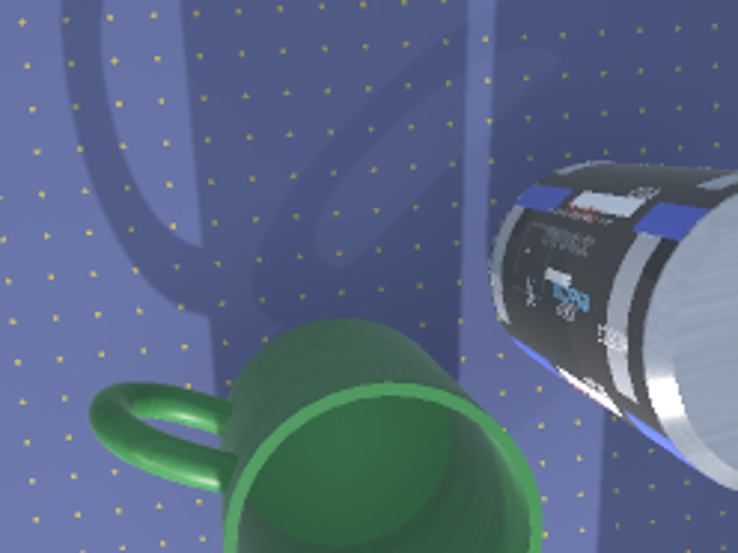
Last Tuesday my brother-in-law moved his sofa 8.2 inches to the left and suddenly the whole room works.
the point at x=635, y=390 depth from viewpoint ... 8.3 inches
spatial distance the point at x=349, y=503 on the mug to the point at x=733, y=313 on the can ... 6 inches
